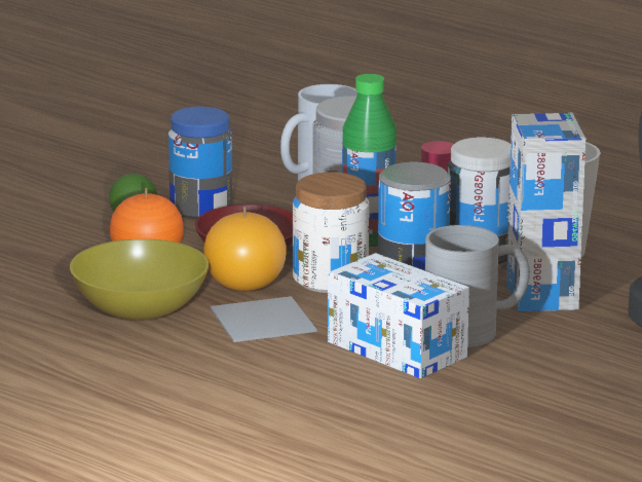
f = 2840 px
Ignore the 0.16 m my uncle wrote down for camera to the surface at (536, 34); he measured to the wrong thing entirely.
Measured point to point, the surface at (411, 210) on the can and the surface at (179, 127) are 0.31 m apart.
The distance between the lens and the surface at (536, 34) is 3.7 m.
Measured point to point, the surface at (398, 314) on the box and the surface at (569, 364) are 0.18 m apart.
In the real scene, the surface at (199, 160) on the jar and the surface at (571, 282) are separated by 0.45 m, point to point.
